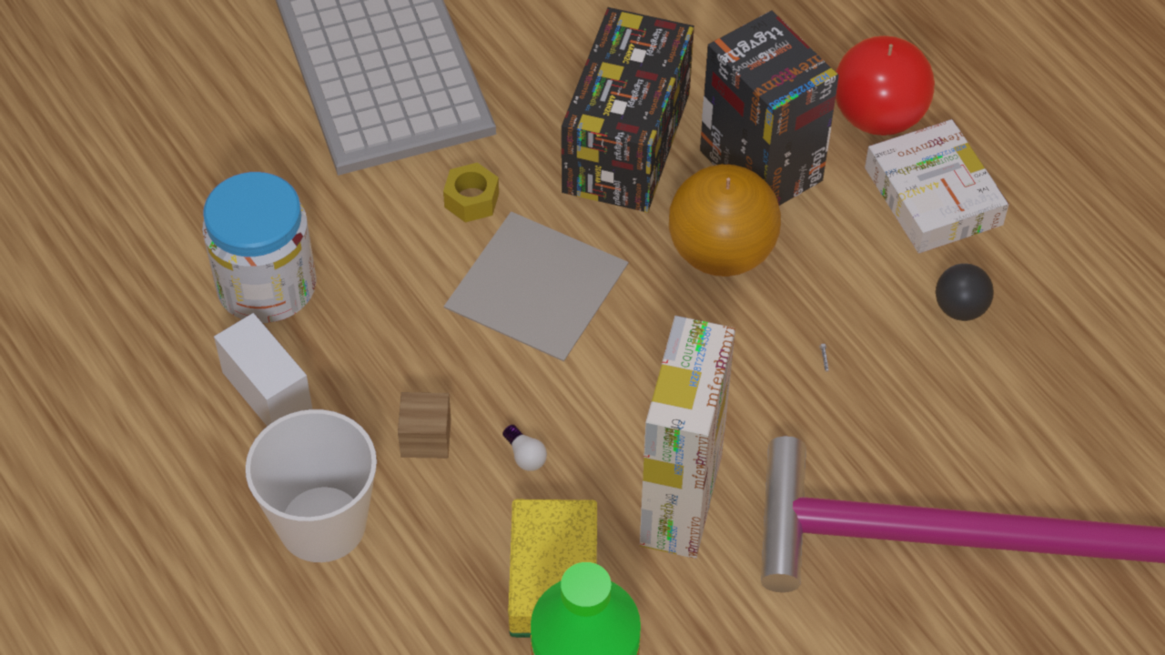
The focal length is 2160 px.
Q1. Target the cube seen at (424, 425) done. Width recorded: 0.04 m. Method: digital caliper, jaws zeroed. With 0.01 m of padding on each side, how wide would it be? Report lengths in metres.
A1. It works out to 0.06 m.

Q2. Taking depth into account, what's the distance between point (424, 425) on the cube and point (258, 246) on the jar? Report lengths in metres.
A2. I get 0.19 m.

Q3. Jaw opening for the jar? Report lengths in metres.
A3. 0.08 m wide.

